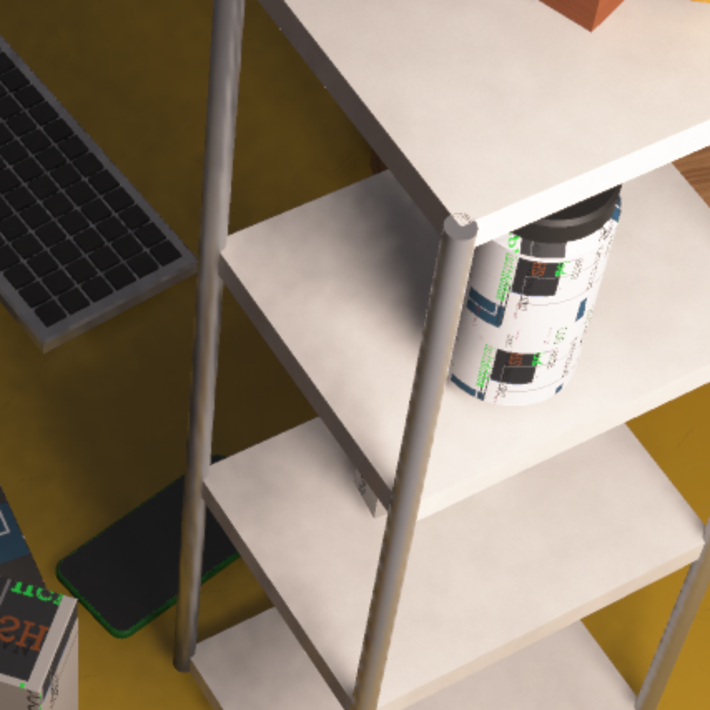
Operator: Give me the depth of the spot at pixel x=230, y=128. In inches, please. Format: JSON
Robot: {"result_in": 43.4}
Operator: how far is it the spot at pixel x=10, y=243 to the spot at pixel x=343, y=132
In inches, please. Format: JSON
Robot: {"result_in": 10.5}
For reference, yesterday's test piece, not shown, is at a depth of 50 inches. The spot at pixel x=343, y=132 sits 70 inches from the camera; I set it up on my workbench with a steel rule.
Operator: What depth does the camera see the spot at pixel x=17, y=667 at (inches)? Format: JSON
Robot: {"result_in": 49.5}
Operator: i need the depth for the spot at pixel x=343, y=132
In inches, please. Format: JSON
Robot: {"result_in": 70}
